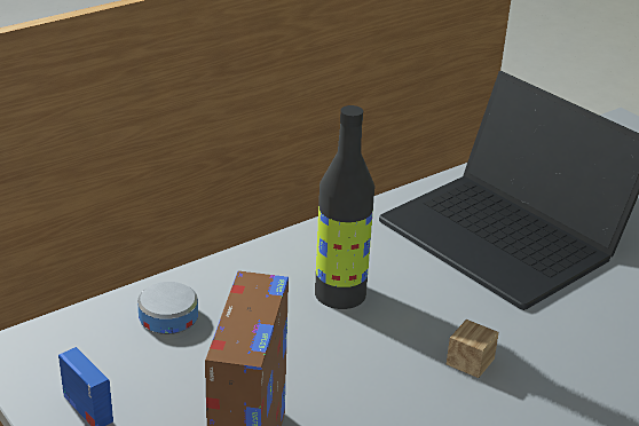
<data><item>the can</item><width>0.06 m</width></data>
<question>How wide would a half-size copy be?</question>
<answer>It works out to 0.03 m.</answer>
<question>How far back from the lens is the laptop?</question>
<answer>The camera is 1.29 m from the laptop.</answer>
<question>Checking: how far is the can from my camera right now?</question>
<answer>It's 1.11 m away.</answer>
